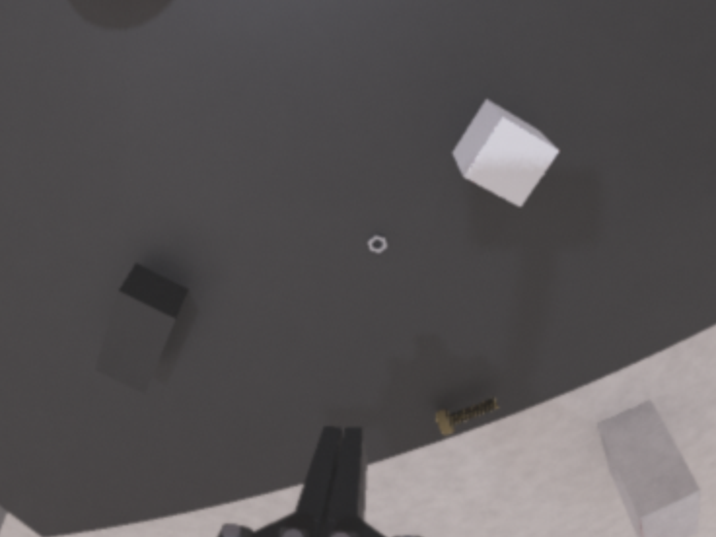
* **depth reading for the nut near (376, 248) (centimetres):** 30
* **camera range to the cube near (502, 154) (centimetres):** 24
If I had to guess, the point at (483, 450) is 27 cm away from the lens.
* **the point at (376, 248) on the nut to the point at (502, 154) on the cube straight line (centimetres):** 10
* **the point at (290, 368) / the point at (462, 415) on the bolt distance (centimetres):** 13
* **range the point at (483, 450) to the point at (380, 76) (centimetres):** 137
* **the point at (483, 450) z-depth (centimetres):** 142
